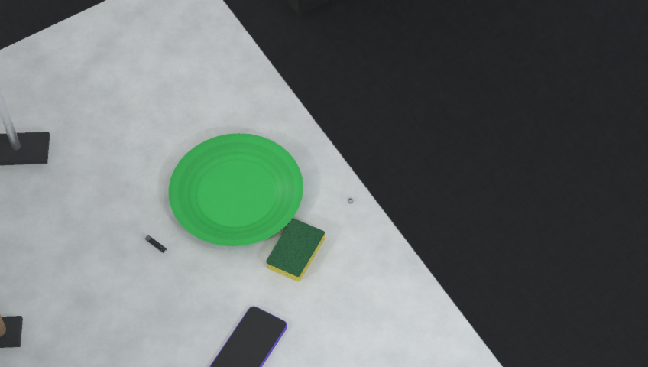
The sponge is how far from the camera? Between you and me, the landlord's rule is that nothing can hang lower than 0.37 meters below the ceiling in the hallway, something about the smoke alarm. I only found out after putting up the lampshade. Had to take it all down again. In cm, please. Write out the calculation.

True size: about 10.7 cm
Edge pixels: (281, 274), (310, 225)
Size in pixels = sqrt((310 - 281)^2 + (274 - 225)^2) = 57 px
Focal length: about 1500 px
Depth = focal length * true size / size in pixels = 1500 * 10.7 / 57 = 281.6 cm
